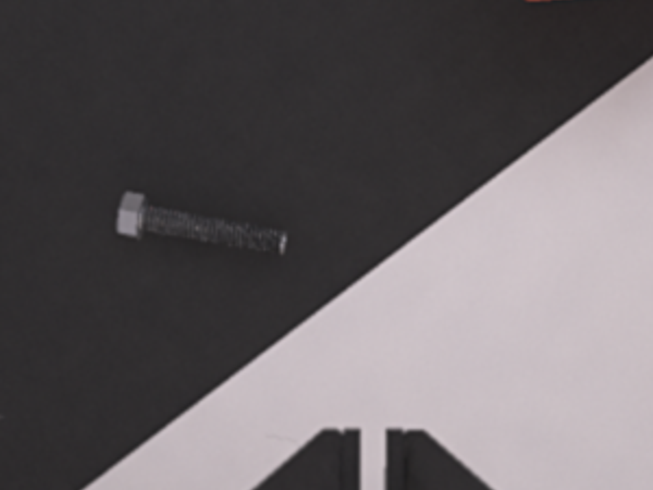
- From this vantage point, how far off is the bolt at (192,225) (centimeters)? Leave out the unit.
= 20.2
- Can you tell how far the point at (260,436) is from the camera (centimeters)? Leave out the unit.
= 22.9
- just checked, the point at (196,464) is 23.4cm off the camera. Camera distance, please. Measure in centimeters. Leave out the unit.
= 23.4
